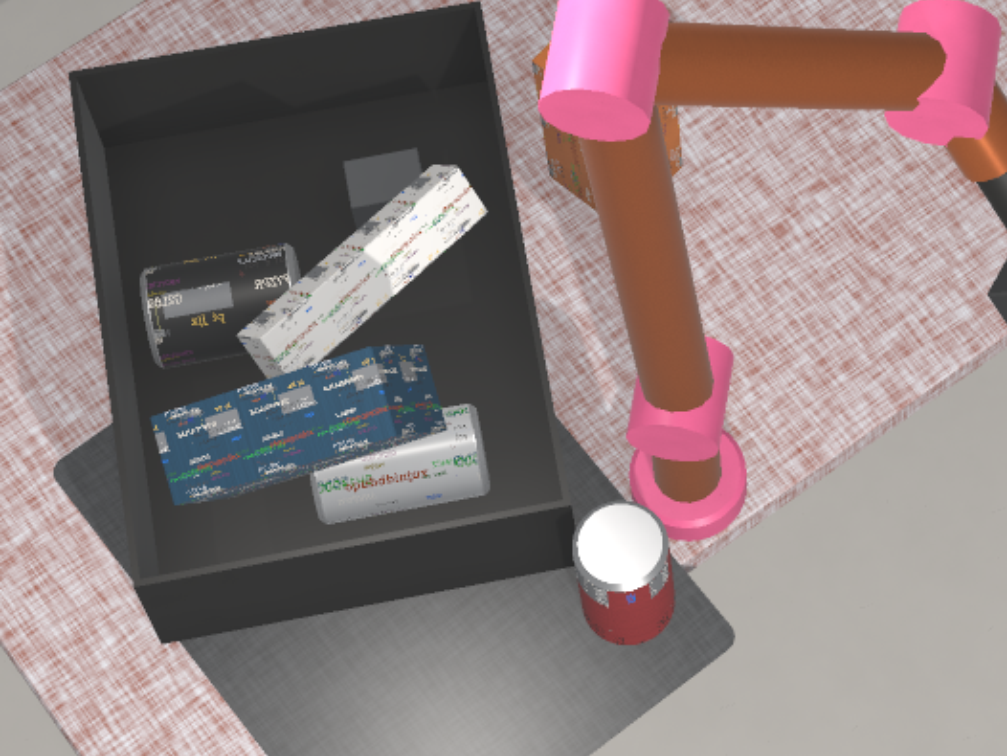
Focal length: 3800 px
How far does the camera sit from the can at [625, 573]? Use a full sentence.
Relative to the camera, the can at [625, 573] sits at a depth of 258 centimetres.
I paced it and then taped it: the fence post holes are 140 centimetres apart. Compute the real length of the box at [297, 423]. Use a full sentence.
The longest visible dimension of the box at [297, 423] is 19 centimetres.
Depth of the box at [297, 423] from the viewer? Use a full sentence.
The camera sees the box at [297, 423] at a depth of 257 centimetres.
